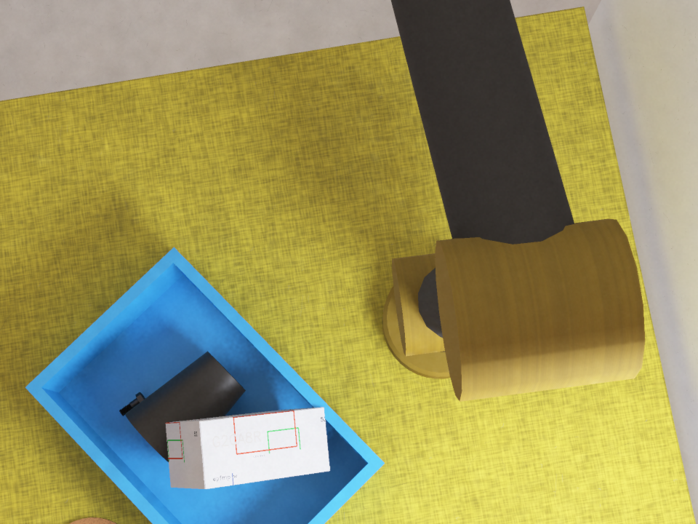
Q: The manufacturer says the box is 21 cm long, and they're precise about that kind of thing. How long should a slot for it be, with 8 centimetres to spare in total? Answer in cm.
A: 29 centimetres.
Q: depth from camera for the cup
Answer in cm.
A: Roughly 161.8 centimetres.
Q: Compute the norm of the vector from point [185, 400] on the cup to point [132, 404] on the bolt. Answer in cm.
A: Roughly 12.3 centimetres.
